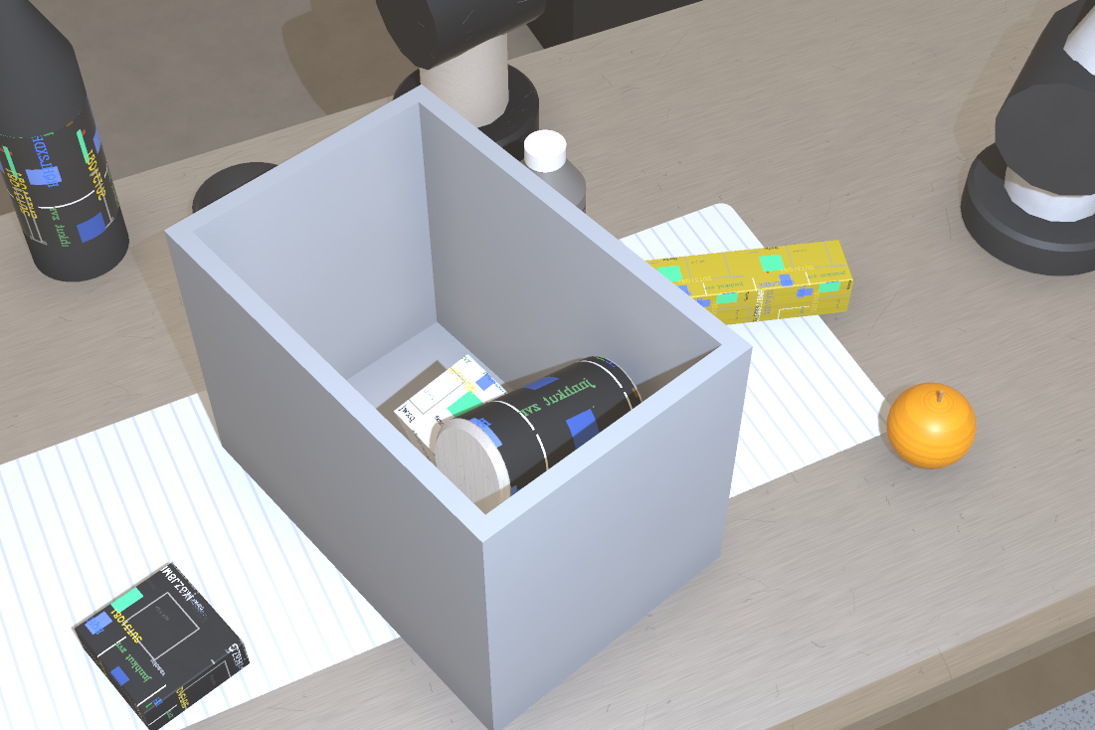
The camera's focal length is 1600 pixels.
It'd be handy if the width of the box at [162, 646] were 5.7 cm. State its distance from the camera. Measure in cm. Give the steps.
Real span ≈ 7.7 cm
Edges: (111, 682), (213, 608)
Span in the image = √((213 - 111)² + (682 - 608)²) = 126 px
Distance = focal length × real span / span in the image = 1600 × 7.7 / 126 = 97.8 cm
